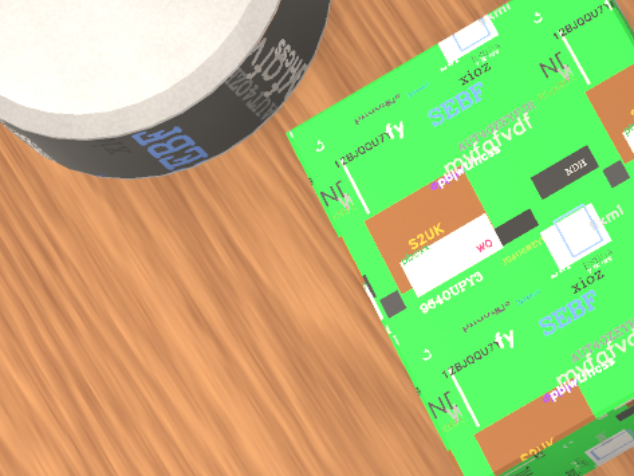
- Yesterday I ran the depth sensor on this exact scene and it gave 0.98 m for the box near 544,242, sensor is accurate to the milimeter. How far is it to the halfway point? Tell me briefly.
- That would be 0.49 m.
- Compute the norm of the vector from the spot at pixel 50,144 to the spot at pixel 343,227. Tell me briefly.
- It comes to 0.101 m.
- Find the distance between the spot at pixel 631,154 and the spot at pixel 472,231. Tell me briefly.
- Straight line: 0.051 m.
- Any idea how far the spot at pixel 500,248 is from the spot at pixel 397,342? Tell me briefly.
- Straight line: 0.04 m.
